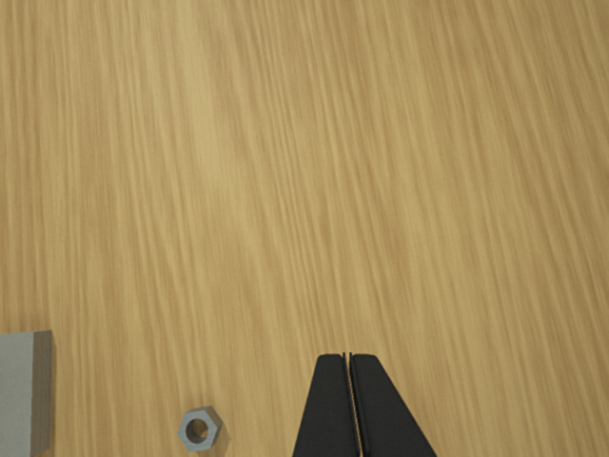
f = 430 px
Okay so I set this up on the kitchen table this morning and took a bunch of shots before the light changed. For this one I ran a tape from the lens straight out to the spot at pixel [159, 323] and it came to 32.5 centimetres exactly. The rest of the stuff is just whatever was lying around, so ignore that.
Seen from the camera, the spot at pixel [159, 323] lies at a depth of 32.5 centimetres.
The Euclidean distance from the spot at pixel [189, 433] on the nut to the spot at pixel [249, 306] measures 9.8 centimetres.
